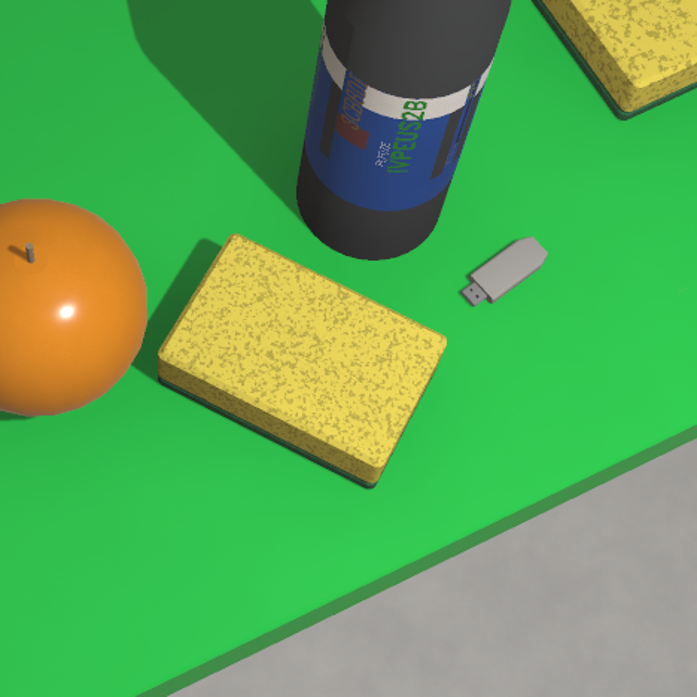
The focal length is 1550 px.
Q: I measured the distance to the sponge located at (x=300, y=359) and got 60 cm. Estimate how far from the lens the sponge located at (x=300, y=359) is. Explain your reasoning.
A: Distance ~ 60.0 cm (given)
No estimate is needed, so the answer is 60.0 cm.
